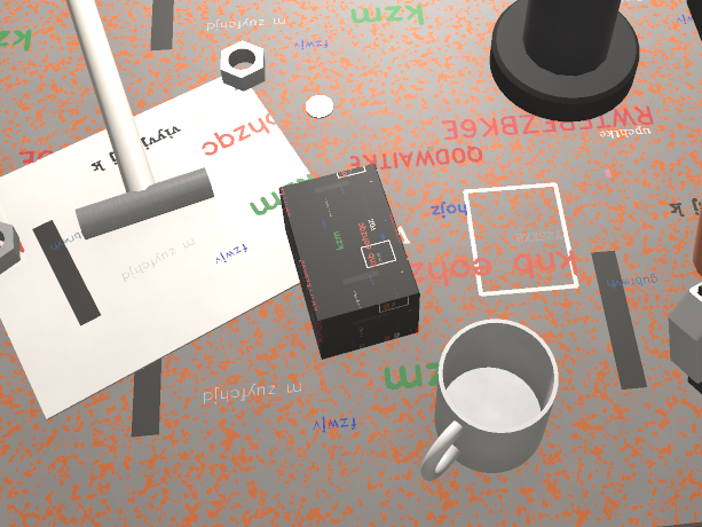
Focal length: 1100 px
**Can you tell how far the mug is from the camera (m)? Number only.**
0.843

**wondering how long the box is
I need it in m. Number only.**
0.136

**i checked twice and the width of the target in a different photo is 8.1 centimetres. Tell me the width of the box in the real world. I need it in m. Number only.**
0.082

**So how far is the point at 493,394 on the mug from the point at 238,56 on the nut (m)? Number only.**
0.394

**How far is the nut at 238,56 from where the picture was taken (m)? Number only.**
1.02

